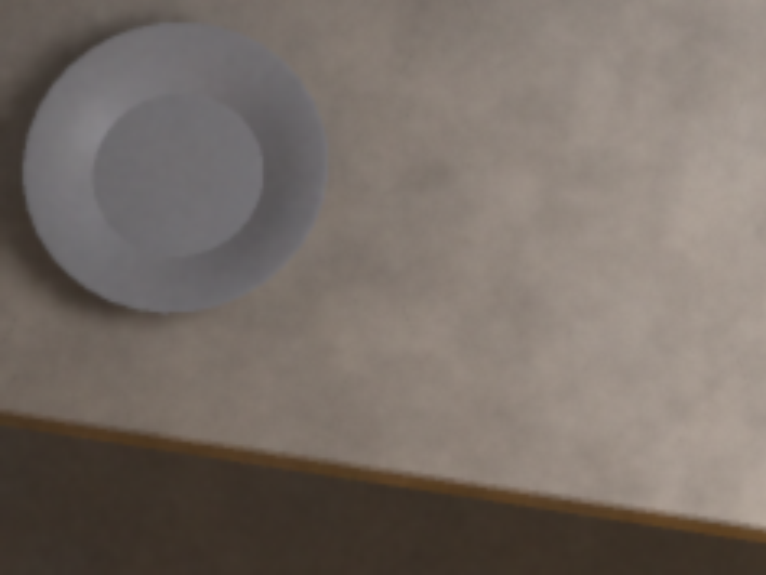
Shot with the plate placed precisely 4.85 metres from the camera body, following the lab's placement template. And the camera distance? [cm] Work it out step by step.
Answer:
Depth = 485.0 cm, as given
So the depth is 485.0 cm.
